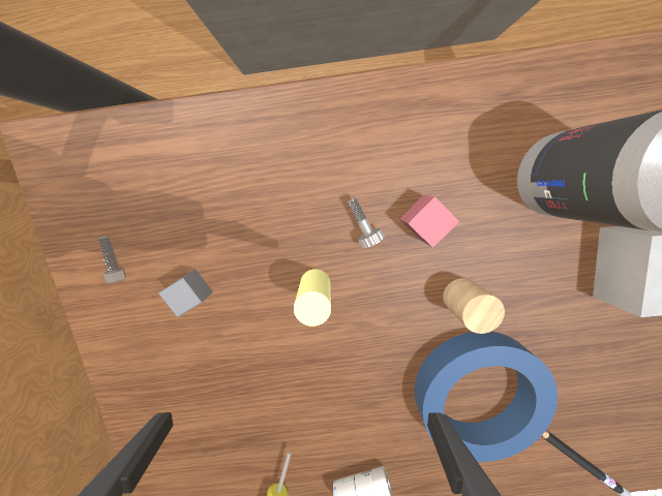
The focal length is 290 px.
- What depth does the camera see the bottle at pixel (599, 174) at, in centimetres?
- 15.6 cm.
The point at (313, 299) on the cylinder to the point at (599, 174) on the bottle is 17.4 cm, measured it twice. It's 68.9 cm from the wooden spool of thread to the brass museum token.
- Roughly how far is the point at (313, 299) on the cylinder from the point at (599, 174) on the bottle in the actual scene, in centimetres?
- 17.4 cm, as you mentioned.
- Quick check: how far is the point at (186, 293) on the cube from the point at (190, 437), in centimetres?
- Straight line: 15.4 cm.
